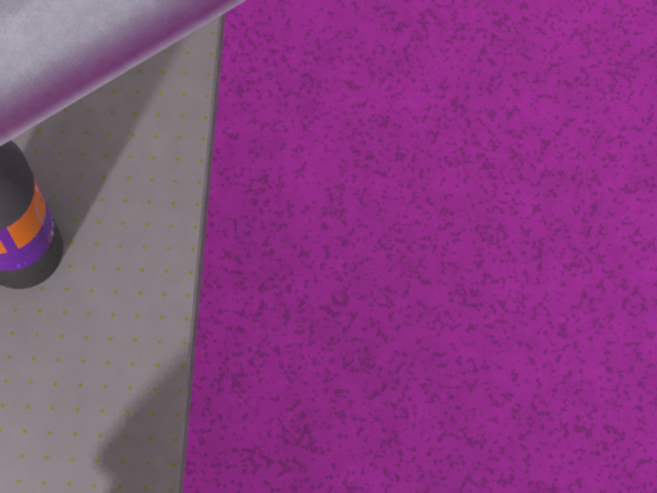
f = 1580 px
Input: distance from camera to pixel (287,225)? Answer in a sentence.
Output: It's about 1993 mm away.
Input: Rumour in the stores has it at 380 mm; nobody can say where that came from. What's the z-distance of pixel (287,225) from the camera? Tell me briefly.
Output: Approximately 1993 mm.
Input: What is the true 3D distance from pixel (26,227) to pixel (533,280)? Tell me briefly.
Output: About 1041 mm apart.
